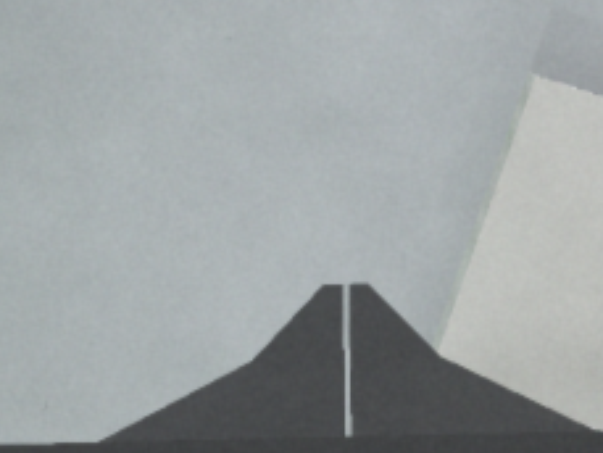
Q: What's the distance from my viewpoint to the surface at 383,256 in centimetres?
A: About 27 centimetres.
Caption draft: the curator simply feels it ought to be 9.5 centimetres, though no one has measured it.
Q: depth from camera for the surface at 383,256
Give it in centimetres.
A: About 27 centimetres.
